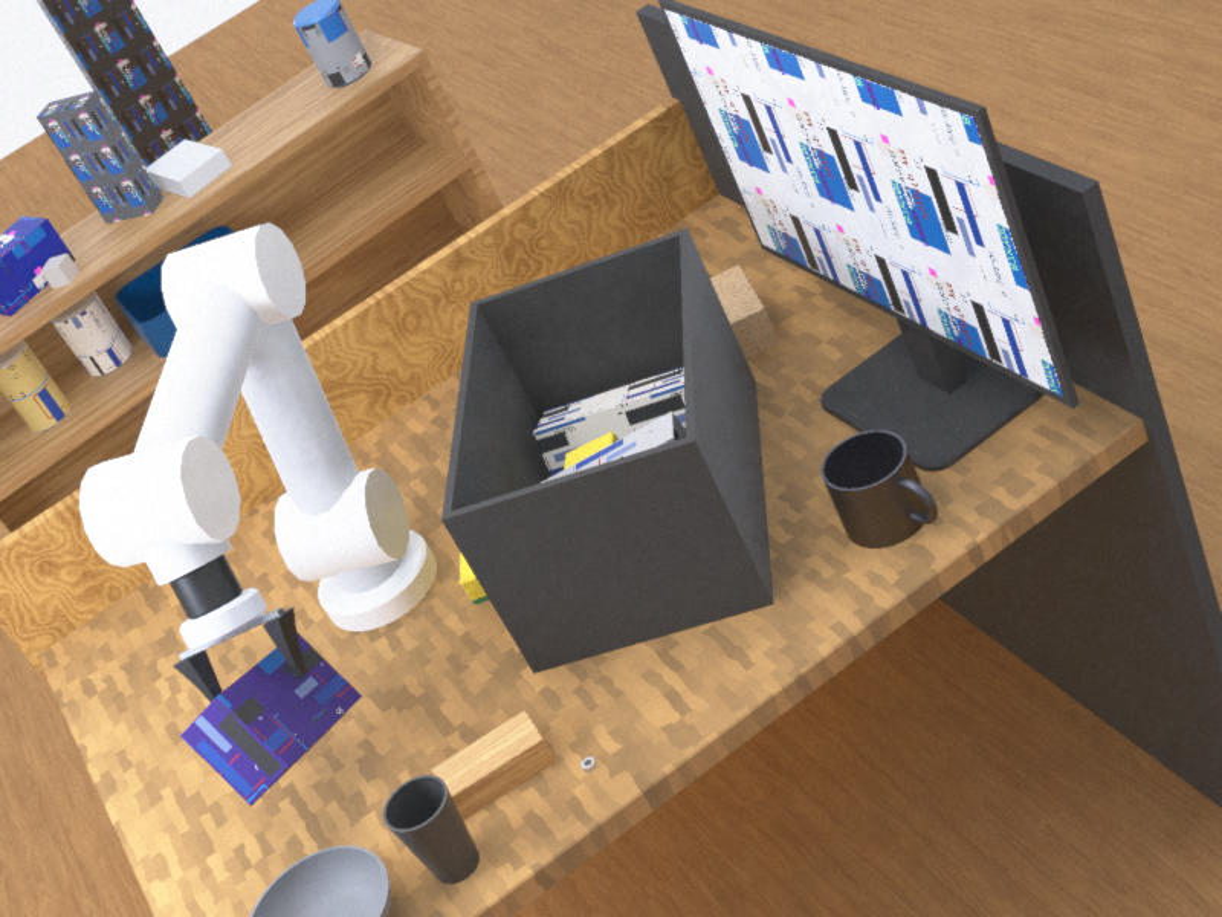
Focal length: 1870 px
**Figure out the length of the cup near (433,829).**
10 centimeters

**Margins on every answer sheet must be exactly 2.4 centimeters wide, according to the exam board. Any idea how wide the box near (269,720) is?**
10 centimeters

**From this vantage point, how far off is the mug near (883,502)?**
182 centimeters

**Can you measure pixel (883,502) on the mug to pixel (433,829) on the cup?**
53 centimeters

